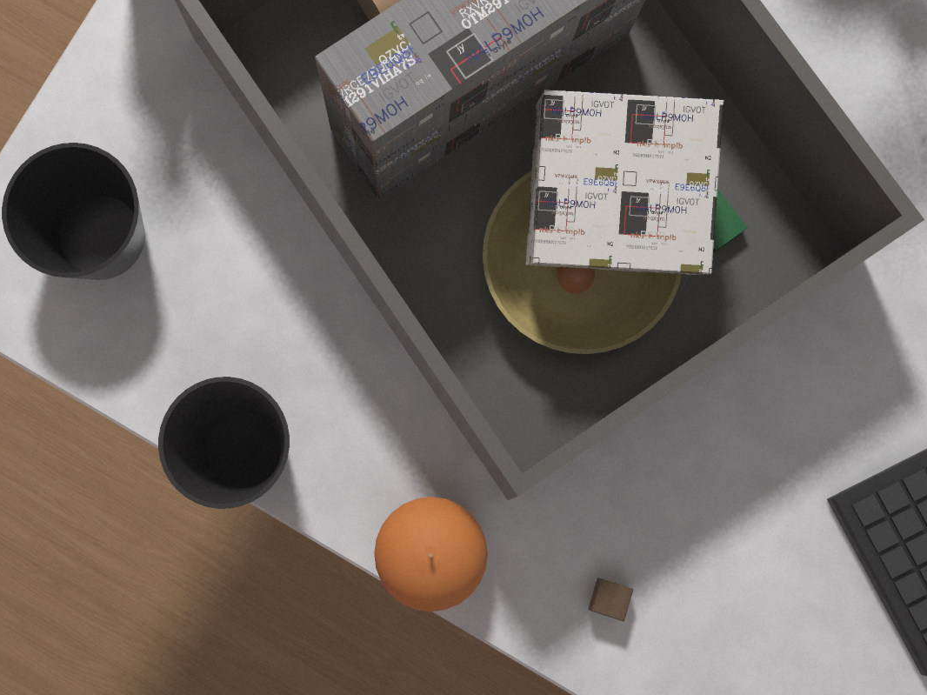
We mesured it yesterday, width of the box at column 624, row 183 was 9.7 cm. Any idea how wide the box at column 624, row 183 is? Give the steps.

Actual size ≈ 9.7 cm (from the question)
So the width is 9.7 cm.
